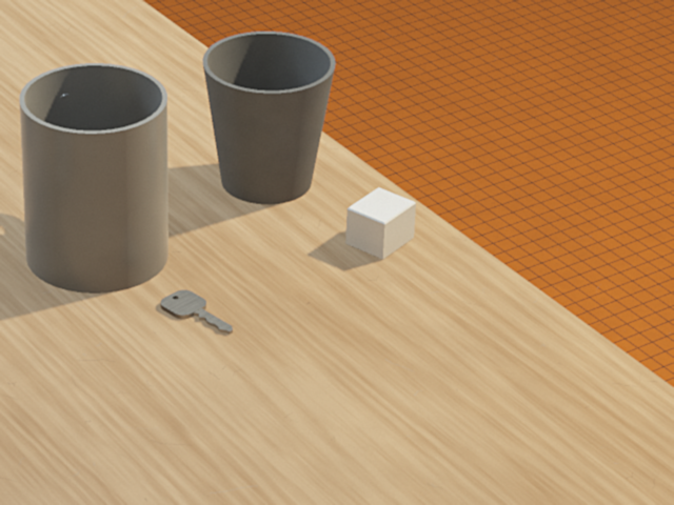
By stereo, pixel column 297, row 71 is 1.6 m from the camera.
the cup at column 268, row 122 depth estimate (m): 1.54
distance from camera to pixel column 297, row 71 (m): 1.6
